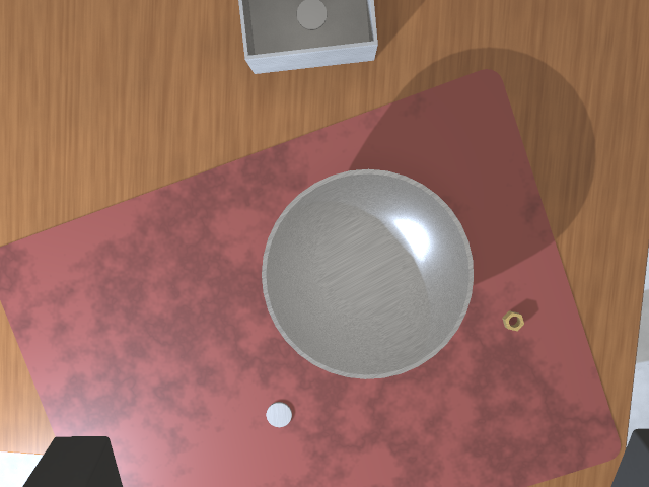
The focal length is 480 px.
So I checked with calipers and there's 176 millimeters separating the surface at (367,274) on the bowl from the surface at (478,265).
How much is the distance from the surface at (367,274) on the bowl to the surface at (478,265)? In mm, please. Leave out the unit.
176

